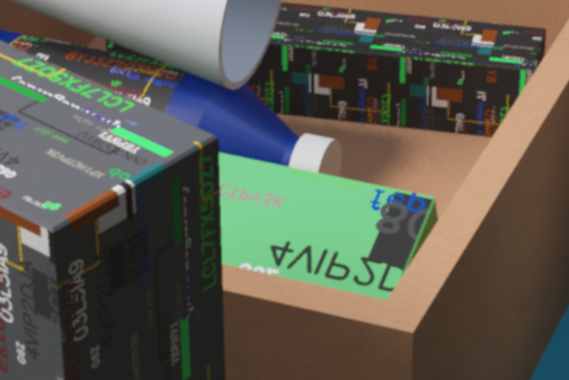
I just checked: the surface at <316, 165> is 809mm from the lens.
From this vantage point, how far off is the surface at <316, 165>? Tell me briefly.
809mm.

